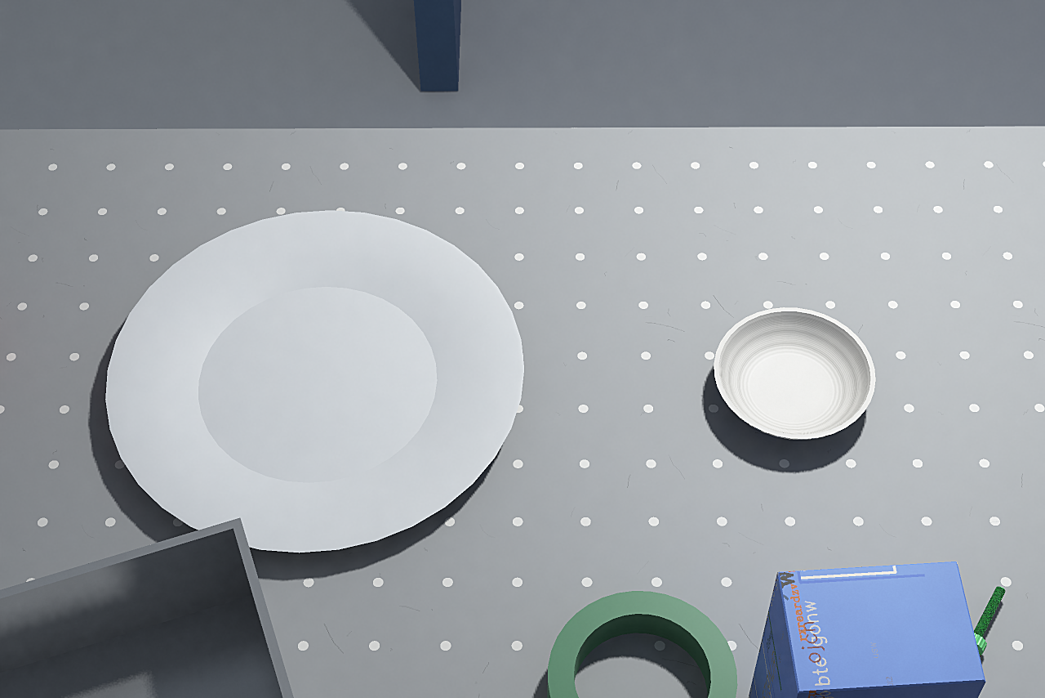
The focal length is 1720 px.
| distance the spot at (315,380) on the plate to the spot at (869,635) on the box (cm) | 41.7 |
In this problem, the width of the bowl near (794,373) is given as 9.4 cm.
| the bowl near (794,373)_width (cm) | 9.4 |
